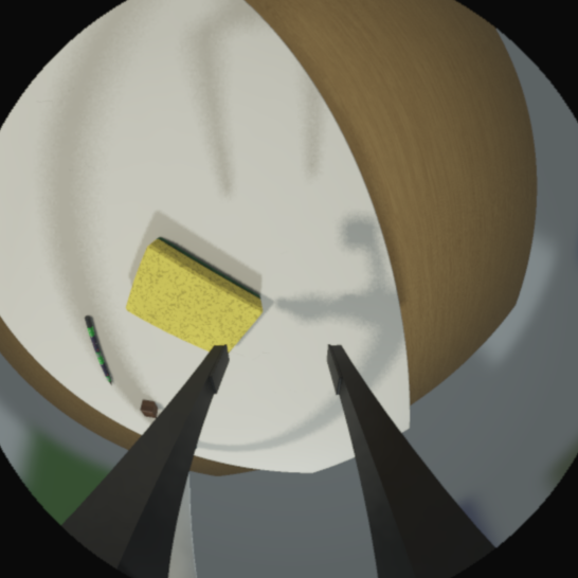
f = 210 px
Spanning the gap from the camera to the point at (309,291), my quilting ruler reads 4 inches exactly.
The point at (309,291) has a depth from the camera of 4 inches.
